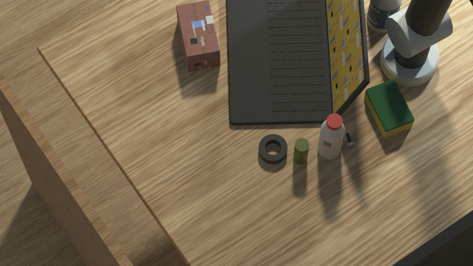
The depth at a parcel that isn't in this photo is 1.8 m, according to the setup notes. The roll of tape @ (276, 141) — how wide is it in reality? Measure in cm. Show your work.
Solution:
Depth ≈ 241.1 cm
Endpoints: (258, 149), (287, 149)
Apparent size = 287 - 258 = 29 px
Focal length ≈ 1220 px
True size = depth * apparent size / focal length = 241.1 * 29 / 1220 = 5.7 cm
